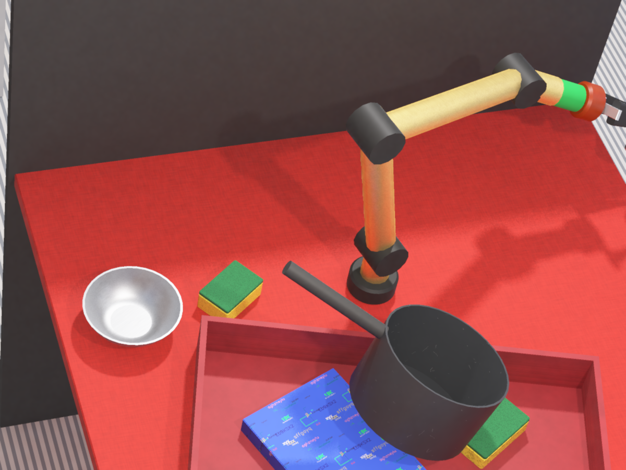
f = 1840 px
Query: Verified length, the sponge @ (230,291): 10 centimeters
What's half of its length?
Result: That comes to 5 centimeters.
